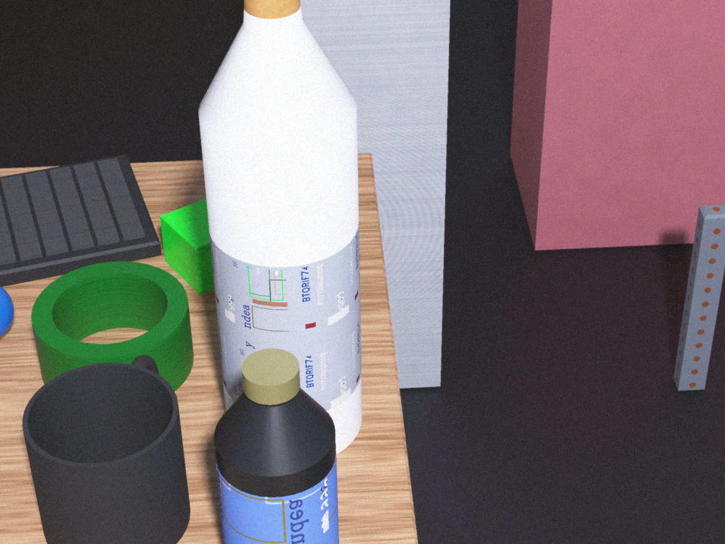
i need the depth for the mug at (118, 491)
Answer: Around 83 cm.
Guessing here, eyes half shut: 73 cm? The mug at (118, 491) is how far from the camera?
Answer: Maybe 83 cm.
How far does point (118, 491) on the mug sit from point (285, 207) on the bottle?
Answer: Approximately 18.3 cm.
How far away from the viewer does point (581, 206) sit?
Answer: The depth is 256.8 cm.
